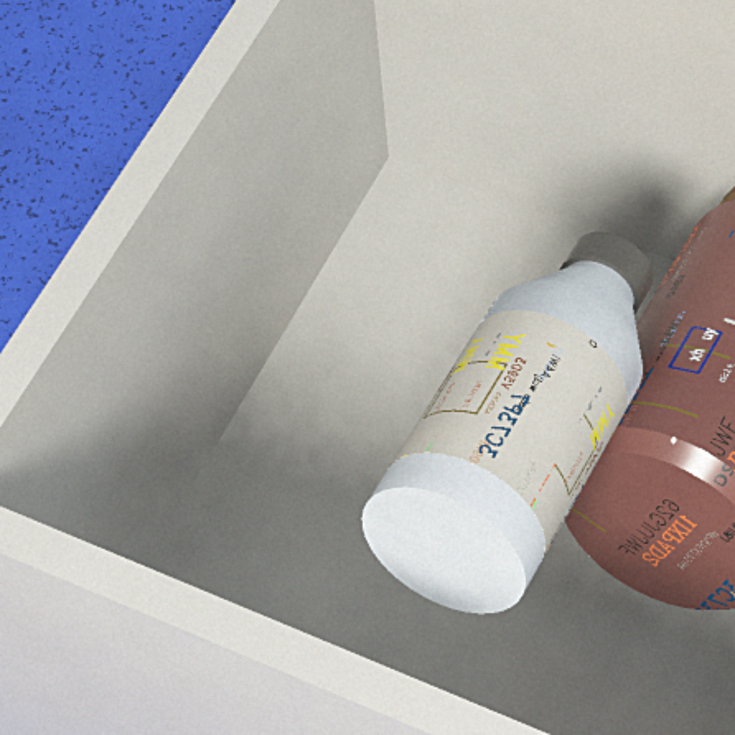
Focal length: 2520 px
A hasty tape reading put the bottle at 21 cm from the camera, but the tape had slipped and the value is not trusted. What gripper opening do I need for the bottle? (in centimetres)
5.5 cm.
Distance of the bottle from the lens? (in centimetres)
77.9 cm.
